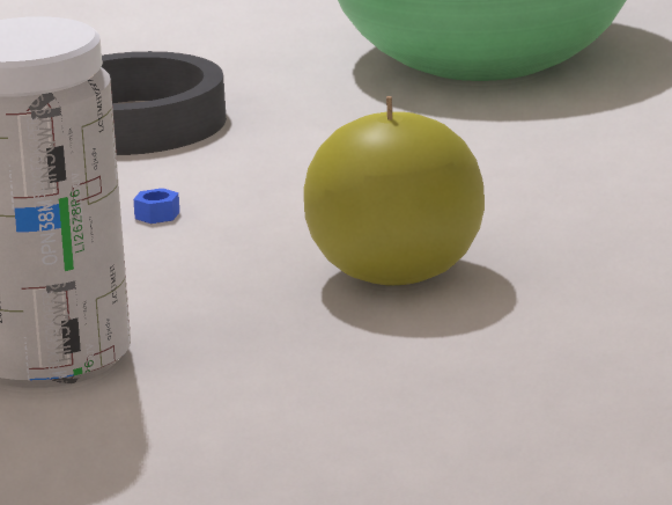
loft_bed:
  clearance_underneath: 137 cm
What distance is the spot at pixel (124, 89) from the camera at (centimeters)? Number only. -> 175
